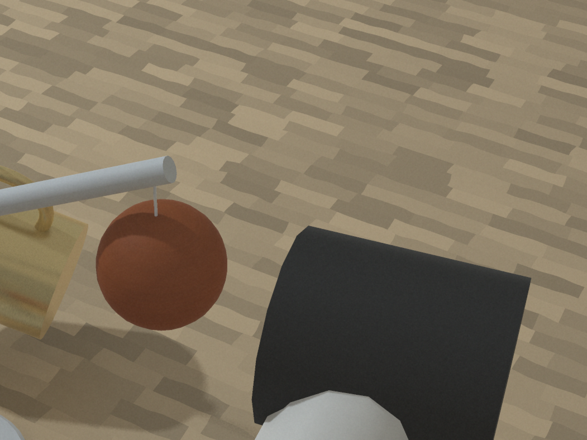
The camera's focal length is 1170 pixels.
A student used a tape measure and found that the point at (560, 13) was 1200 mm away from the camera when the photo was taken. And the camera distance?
1200 mm.

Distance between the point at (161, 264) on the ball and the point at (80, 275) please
356 mm.

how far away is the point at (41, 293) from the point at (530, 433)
334 mm.

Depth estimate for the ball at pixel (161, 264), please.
537 mm.

